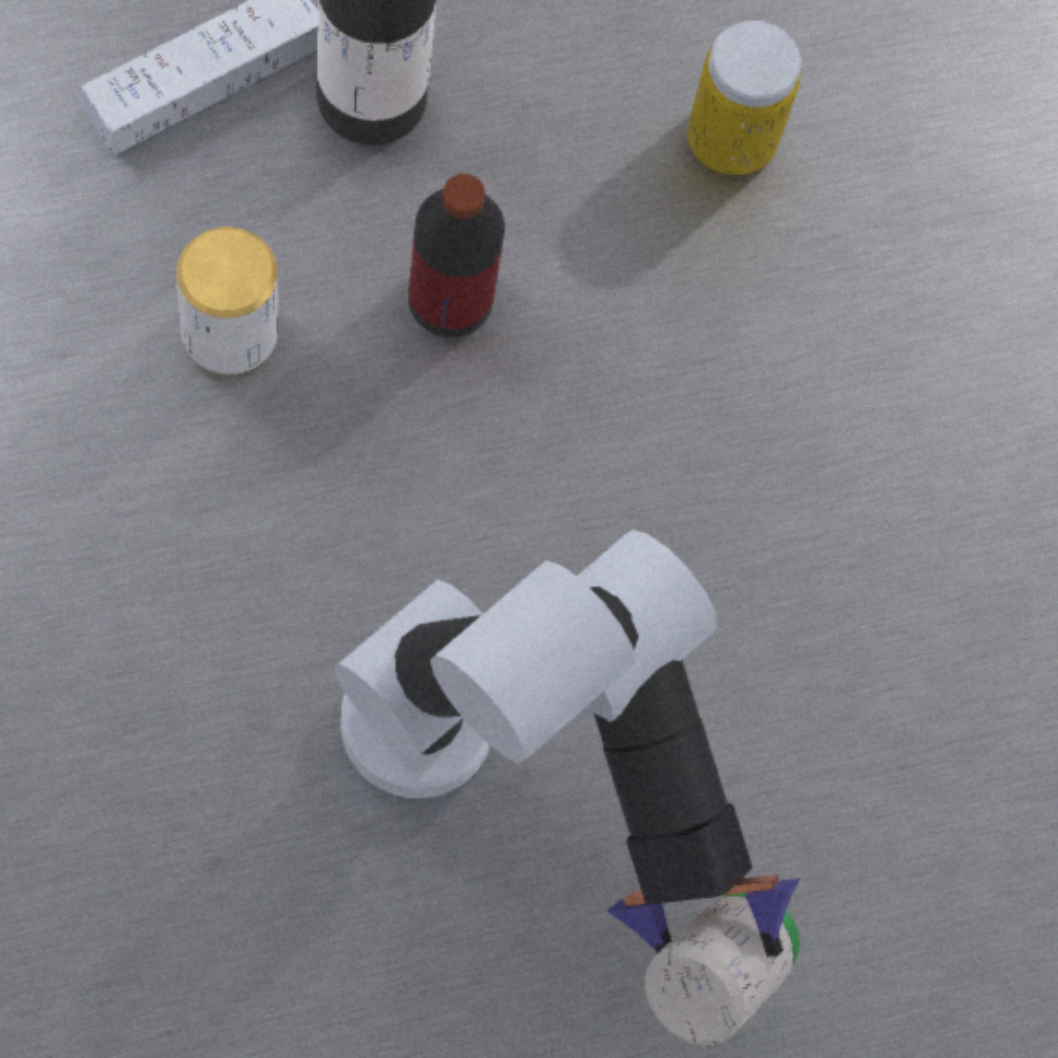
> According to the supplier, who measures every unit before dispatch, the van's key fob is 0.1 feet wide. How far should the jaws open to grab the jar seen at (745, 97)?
0.2 feet.
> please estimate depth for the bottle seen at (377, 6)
6.7 feet.
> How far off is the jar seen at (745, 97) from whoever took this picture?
6.9 feet.
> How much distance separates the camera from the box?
7.2 feet.
